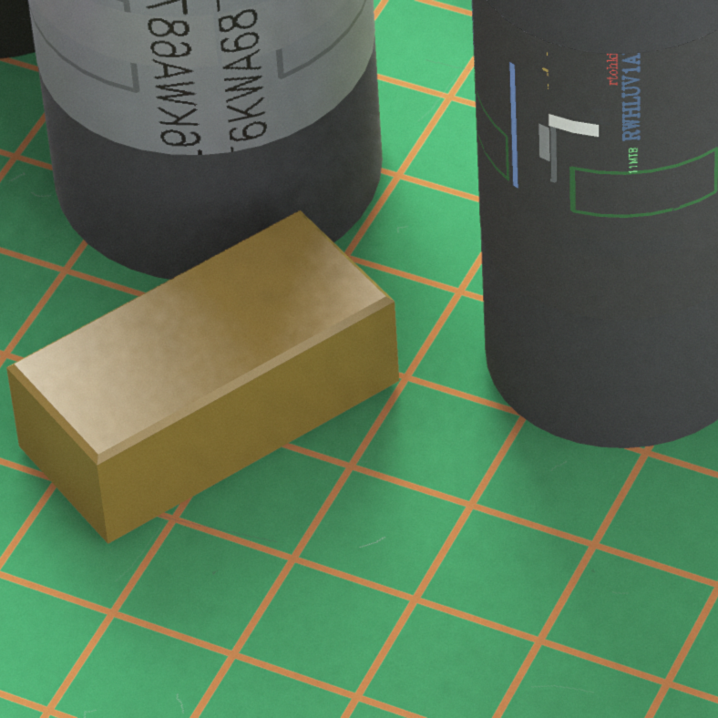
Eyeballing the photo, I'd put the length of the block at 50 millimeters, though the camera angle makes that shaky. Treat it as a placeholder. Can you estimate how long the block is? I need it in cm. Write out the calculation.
Depth ≈ 90.0 cm
Opposite edges: (38, 466), (371, 280)
Apparent size = √((371 − 38)² + (466 − 280)²) = 381 px
Focal length ≈ 4190 px
Physical size = depth × apparent size / focal length = 90.0 × 381 / 4190 = 8.2 cm
